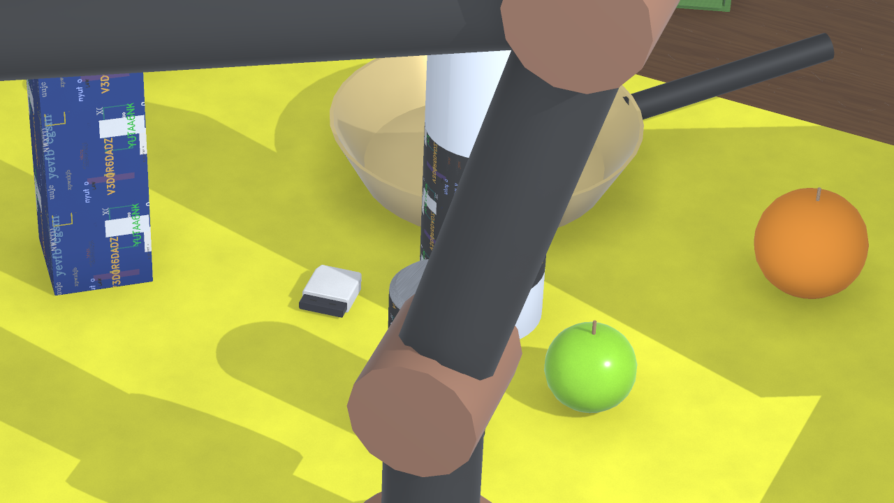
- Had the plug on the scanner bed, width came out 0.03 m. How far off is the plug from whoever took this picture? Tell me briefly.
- 1.35 m from the camera.
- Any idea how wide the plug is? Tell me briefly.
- From what you told me, 0.03 m.
